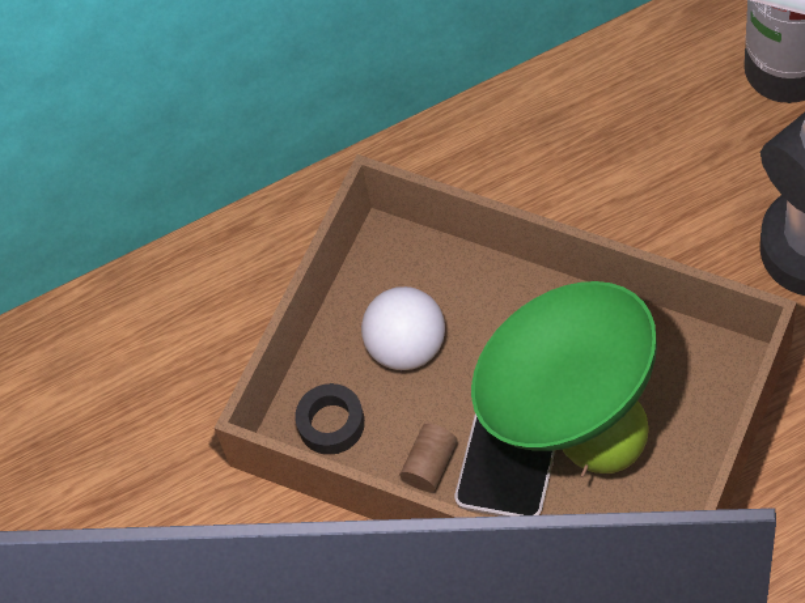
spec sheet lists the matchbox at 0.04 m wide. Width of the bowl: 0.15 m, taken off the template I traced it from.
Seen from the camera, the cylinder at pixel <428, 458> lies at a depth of 1.71 m.
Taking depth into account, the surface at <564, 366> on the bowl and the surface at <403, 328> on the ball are 0.13 m apart.
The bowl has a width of 0.15 m.
